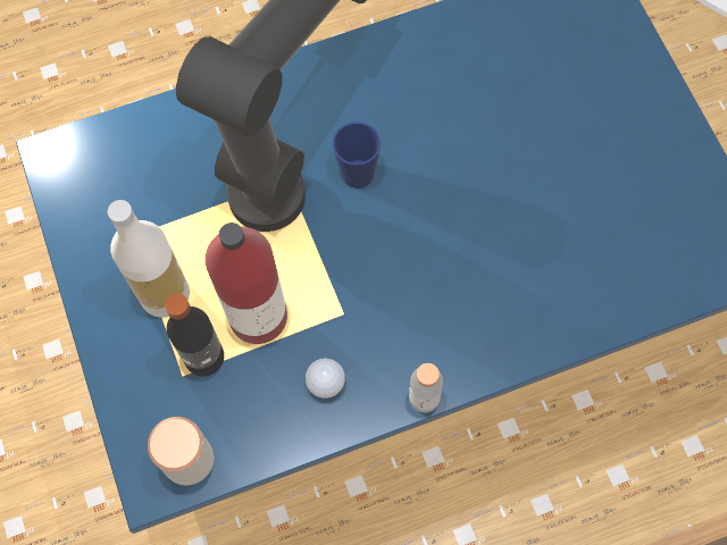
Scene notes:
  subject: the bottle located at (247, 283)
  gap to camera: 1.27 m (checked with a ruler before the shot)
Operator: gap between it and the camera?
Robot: 1.27 m.
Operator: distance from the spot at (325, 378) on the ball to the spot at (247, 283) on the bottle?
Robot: 0.2 m.
